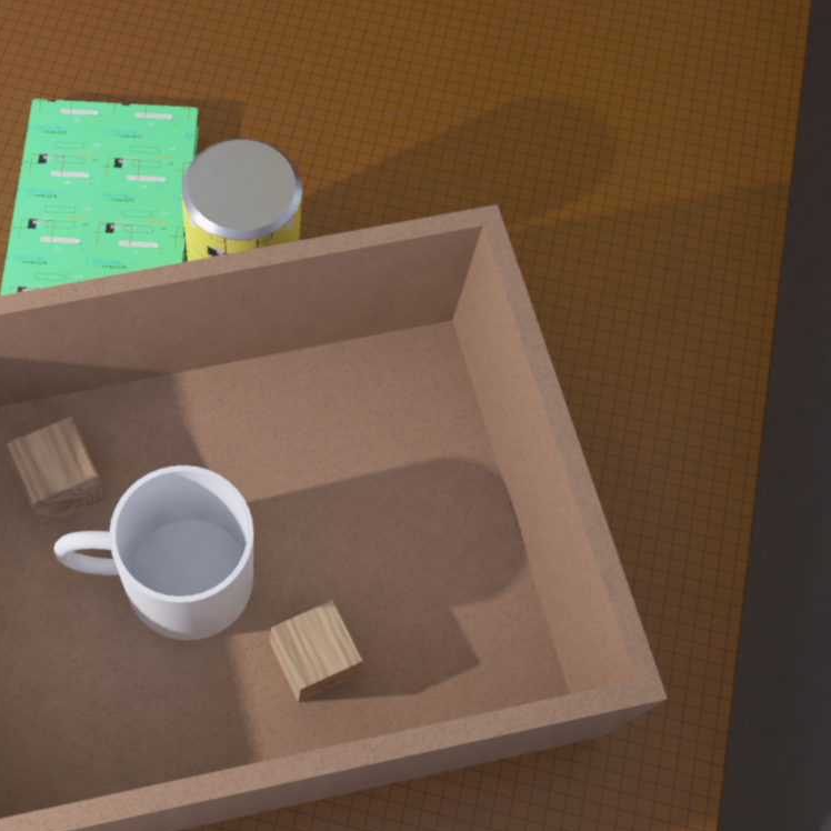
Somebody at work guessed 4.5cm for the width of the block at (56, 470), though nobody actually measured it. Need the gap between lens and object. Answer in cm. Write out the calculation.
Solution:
Physical size ~ 4.3 cm
Edges: (23, 484), (88, 456)
Size in the image = sqrt((88 - 23)**2 + (484 - 456)**2) = 71 px
Focal length ~ 1190 px
Depth = focal length * physical size / size in the image = 1190 * 4.3 / 71 = 72.1 cm
